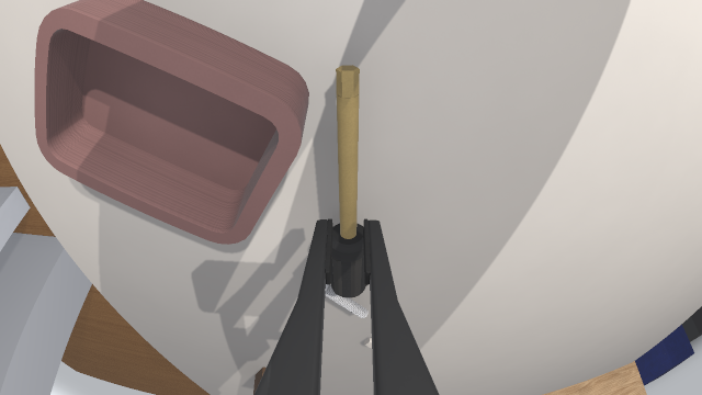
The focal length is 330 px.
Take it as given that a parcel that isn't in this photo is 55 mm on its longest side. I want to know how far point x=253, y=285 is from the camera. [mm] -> Its depth is about 215 mm.
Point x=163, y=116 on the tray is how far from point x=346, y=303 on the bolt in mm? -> I'd say 159 mm.
